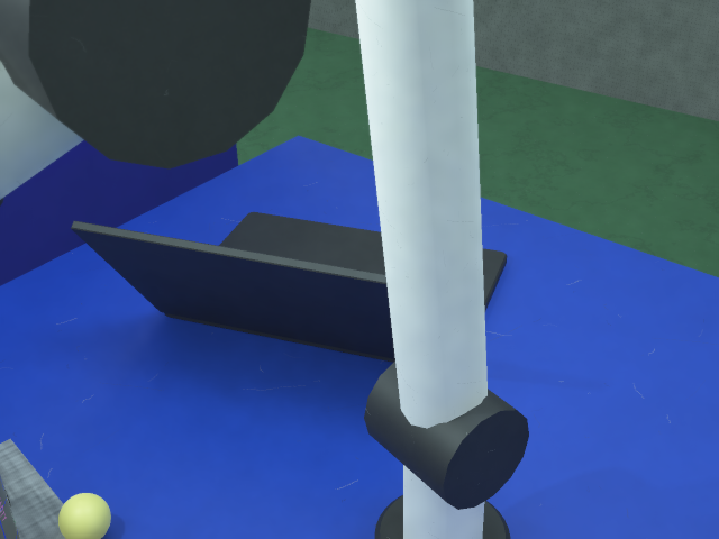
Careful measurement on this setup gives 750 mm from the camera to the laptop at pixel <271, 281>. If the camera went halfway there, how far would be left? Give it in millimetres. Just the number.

375

